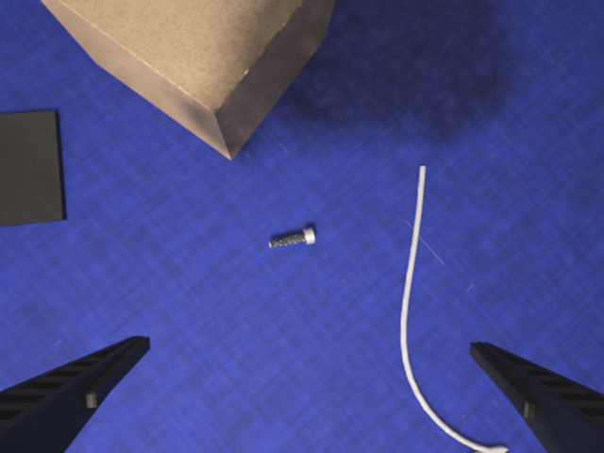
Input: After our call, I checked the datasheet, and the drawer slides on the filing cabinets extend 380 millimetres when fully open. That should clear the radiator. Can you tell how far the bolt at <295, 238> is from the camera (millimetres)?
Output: about 247 millimetres
